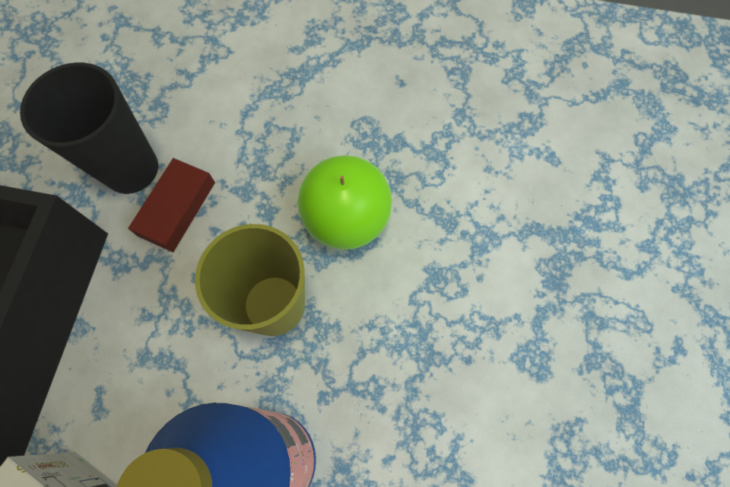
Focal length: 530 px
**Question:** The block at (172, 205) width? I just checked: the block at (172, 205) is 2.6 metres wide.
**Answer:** 2.6 metres can't be right. It looks like about 0.04 metres.

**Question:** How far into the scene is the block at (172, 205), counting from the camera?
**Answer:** about 0.42 metres

